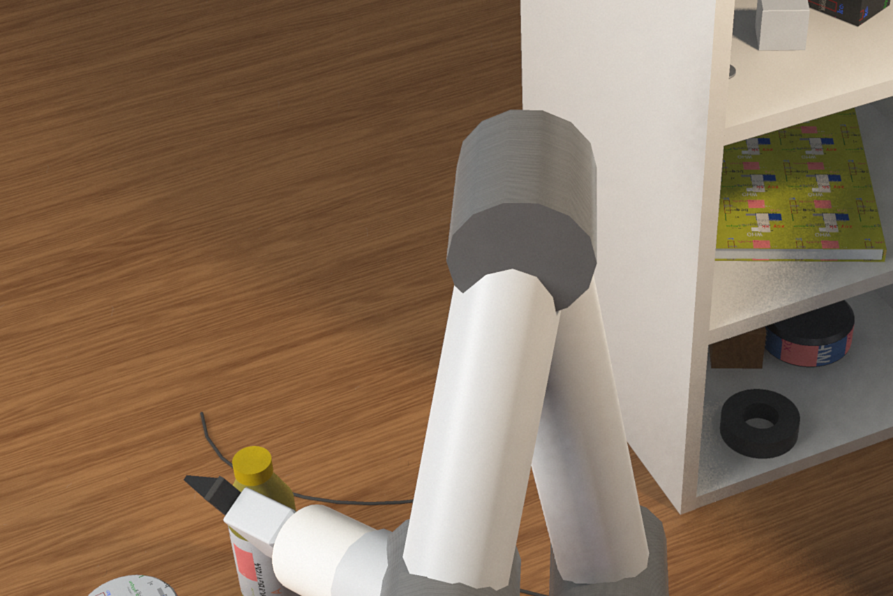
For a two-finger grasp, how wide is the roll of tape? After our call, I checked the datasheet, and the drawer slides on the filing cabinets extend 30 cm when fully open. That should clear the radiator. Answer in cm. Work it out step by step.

Depth ≈ 140.7 cm
Opposite edges: (721, 420), (798, 427)
Size in the image = √((798 - 721)² + (427 - 420)²) = 77 px
Focal length ≈ 1600 px
Physical size = depth · size in the image / focal length = 140.7 · 77 / 1600 = 6.8 cm
